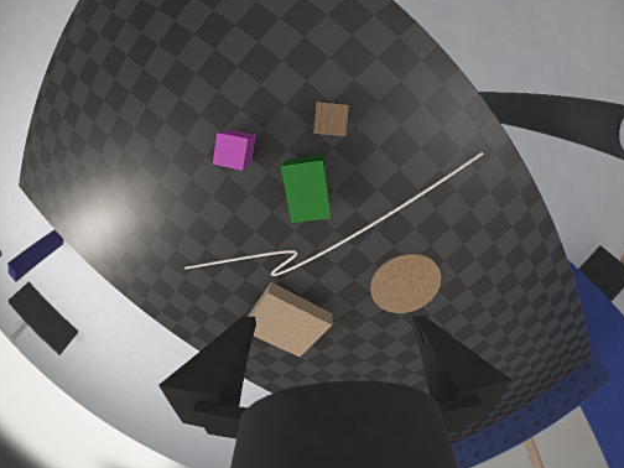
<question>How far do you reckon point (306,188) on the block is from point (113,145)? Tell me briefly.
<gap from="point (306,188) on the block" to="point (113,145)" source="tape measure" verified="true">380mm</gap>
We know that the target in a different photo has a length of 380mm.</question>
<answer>380mm, going by the figure you gave.</answer>
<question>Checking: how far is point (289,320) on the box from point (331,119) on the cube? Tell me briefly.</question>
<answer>366mm</answer>
